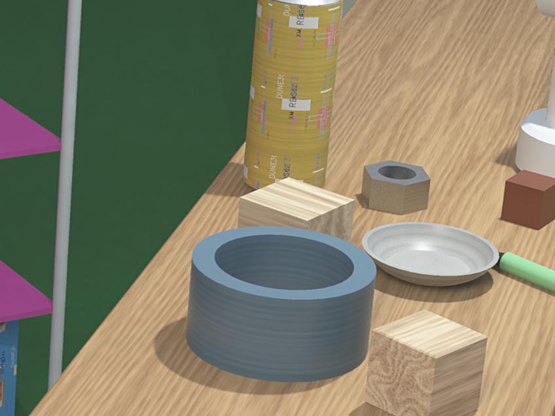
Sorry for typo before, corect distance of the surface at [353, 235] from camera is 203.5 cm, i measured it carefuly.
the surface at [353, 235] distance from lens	203.5 cm
